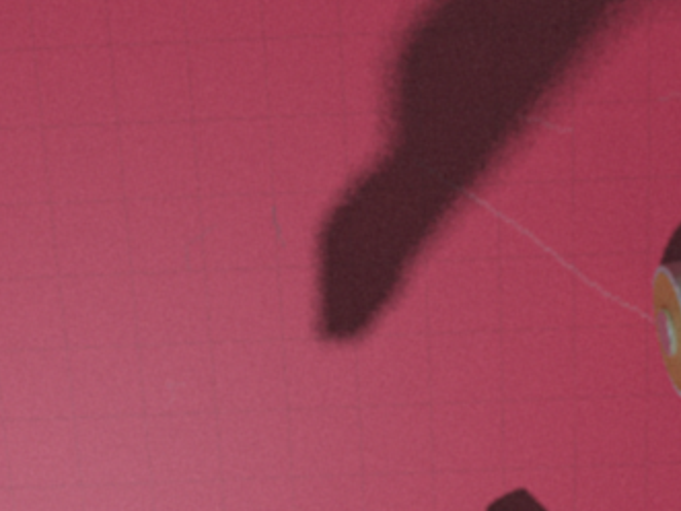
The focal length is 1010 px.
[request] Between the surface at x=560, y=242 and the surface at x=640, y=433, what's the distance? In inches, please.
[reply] 1.7 in
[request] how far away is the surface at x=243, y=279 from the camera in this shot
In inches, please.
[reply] 8.2 in
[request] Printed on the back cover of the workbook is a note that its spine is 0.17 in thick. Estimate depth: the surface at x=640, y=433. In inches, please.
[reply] 8.2 in
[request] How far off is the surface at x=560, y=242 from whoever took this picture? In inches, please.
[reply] 8 in
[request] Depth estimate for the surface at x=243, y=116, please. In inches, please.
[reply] 8 in
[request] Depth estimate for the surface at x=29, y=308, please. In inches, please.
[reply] 8.3 in
